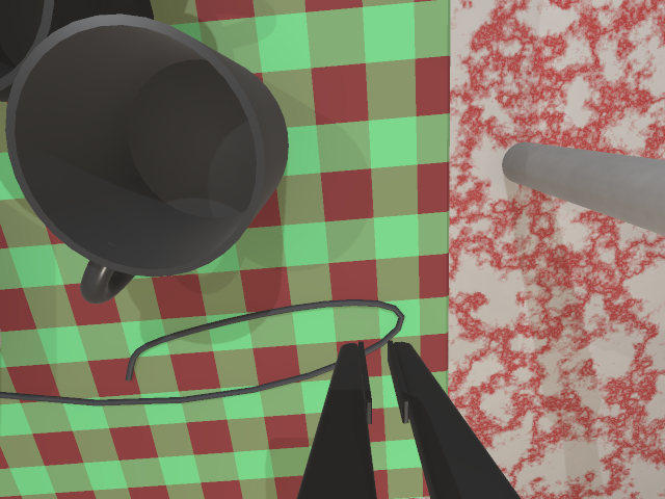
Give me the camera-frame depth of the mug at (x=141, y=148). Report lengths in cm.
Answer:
21.6 cm
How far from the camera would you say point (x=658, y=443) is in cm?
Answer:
115.2 cm
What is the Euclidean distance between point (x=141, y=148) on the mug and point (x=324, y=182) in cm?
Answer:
9.9 cm
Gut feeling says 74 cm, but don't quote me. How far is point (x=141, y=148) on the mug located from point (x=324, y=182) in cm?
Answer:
9.9 cm
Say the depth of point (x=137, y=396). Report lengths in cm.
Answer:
26.9 cm
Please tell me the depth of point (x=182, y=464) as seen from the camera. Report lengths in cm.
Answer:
28.7 cm
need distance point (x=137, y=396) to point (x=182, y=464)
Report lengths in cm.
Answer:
6.2 cm
